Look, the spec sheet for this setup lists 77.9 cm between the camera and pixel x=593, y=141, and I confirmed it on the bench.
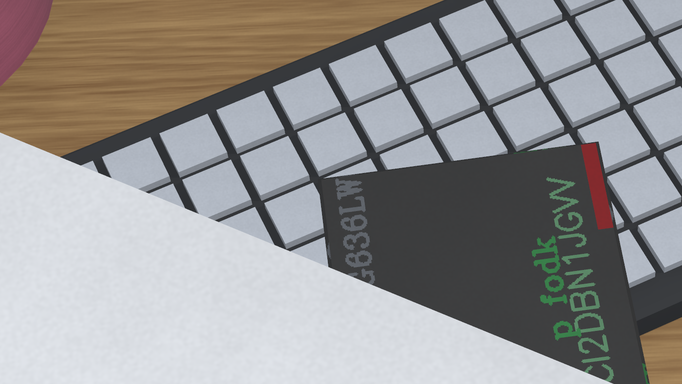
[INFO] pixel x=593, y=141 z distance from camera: 77.9 cm
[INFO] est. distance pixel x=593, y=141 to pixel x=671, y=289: 6.6 cm
